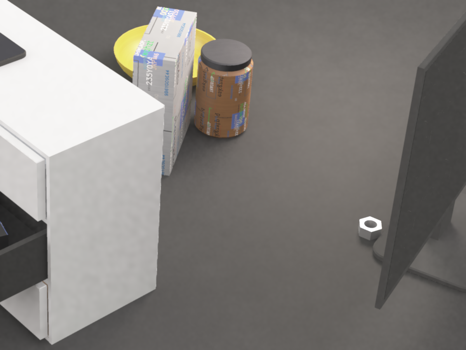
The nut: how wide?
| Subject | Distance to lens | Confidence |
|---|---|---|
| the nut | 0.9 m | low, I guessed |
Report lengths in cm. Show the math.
Depth: about 194.8 cm
Edges: (358, 228), (381, 228)
Apparent size = 381 - 358 = 23 px
Focal length: about 1300 px
Real size = depth * apparent size / focal length = 194.8 * 23 / 1300 = 3.4 cm
